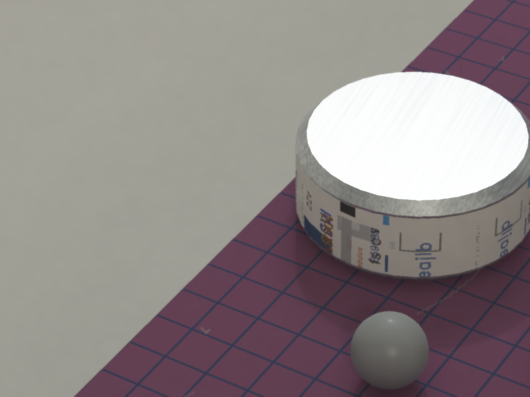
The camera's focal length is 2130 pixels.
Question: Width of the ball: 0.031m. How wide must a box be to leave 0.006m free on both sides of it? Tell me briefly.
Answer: That comes to 0.043m.

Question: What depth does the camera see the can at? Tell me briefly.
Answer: The camera is 0.906m from the can.

